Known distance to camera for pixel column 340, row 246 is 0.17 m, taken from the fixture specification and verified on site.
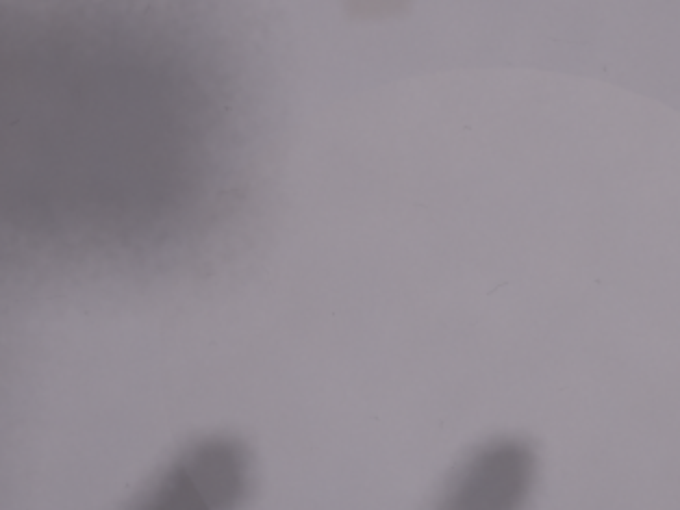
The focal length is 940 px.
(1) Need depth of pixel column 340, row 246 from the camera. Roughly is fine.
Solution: 0.17 m
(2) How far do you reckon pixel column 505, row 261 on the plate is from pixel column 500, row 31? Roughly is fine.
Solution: around 0.04 m
